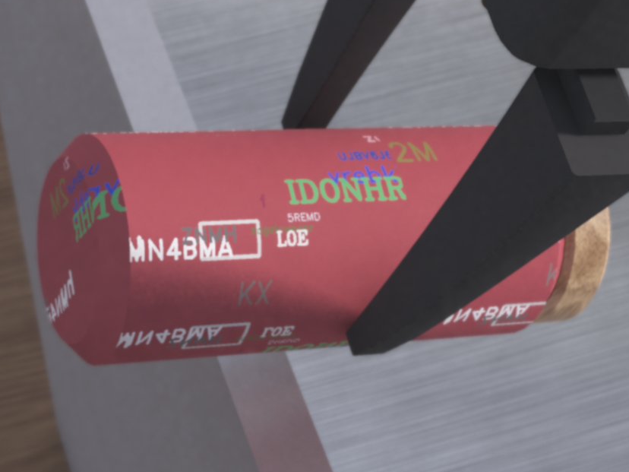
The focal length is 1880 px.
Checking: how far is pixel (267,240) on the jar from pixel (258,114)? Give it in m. Going straight from pixel (267,240) on the jar to pixel (258,114) covers 0.327 metres.
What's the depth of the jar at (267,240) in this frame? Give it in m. Measured from the camera, the jar at (267,240) is 0.48 metres away.
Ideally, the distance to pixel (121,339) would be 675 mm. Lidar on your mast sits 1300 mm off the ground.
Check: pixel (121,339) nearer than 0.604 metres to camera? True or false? true
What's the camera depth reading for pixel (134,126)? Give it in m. Relative to the camera, pixel (134,126) sits at a depth of 0.619 metres.
